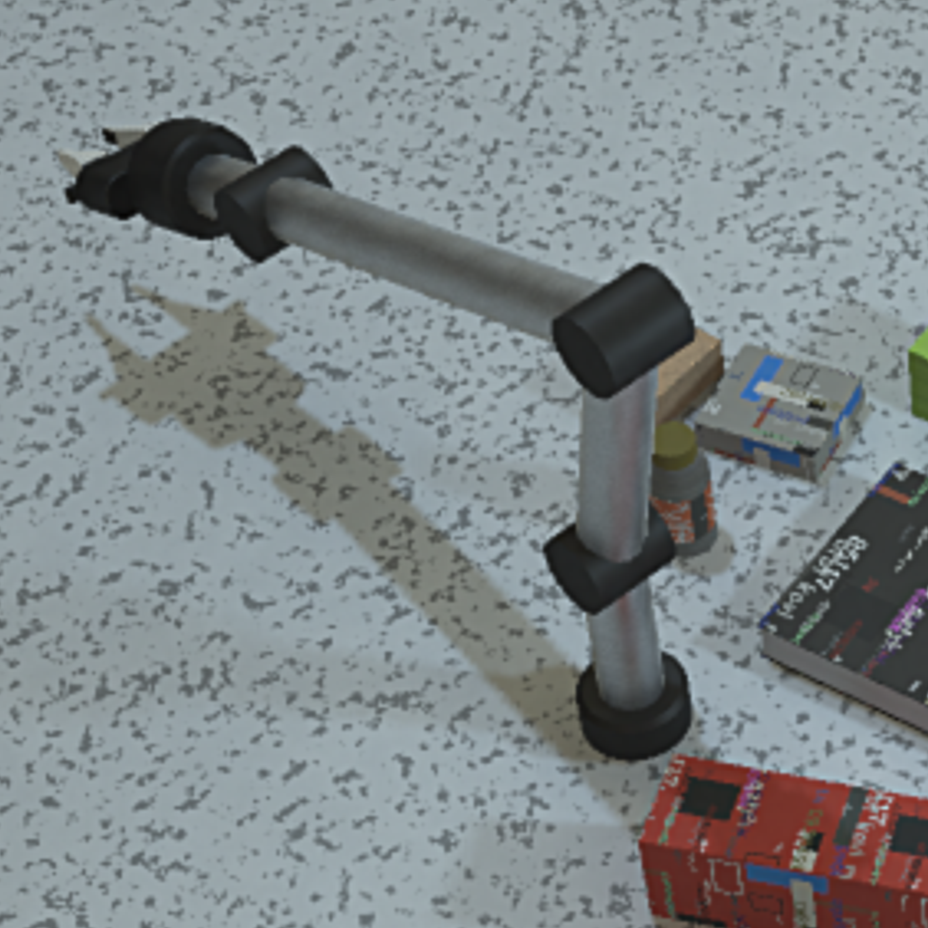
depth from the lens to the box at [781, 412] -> 2.46 m
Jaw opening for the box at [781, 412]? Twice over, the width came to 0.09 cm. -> It looks closer to 0.09 m, so I'd double-check that 0.09 cm.
